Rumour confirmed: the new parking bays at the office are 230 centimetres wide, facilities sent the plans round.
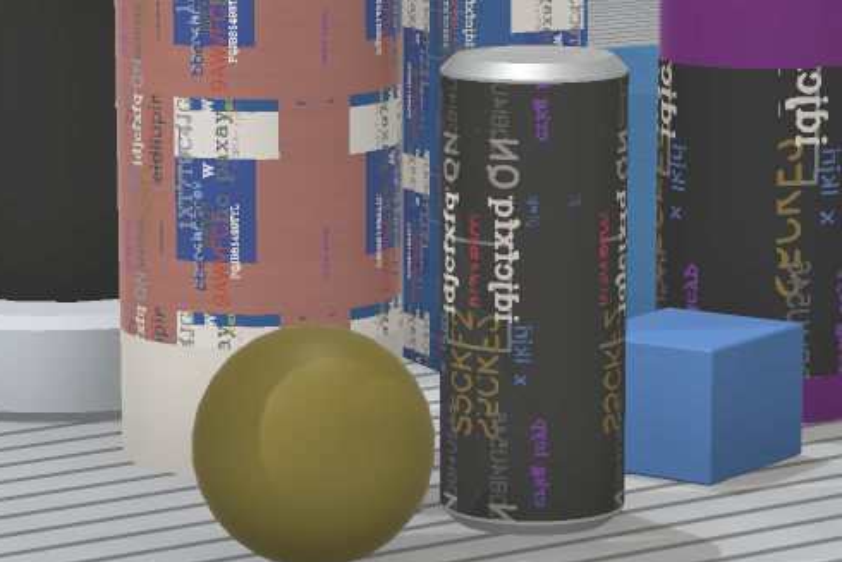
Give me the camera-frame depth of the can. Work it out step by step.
Physical size ≈ 13.9 cm
Edges: (534, 45), (534, 535)
Size in pixels = 535 - 45 = 490 px
Focal length ≈ 3870 px
Depth = focal length × physical size / size in pixels = 3870 × 13.9 / 490 = 109.8 cm
